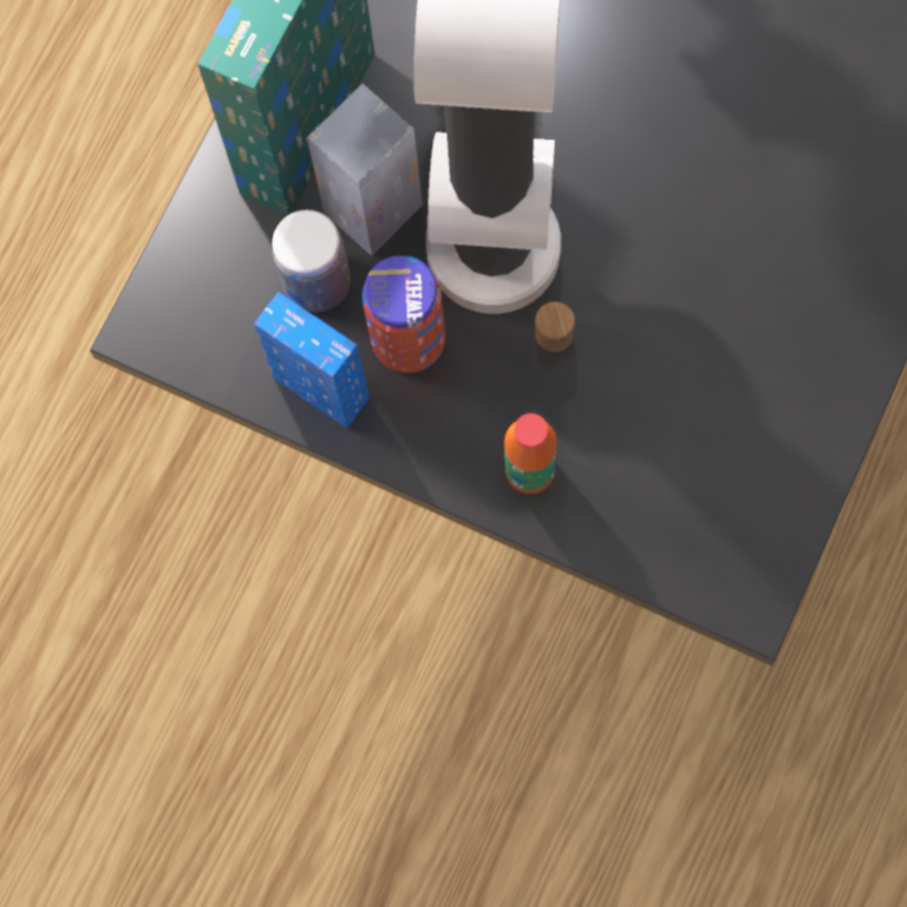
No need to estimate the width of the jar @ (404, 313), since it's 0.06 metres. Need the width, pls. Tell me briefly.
0.06 metres wide.

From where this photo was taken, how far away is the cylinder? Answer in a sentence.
The depth is 1.92 metres.

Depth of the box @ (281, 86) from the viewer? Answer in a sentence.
That's 1.79 metres.

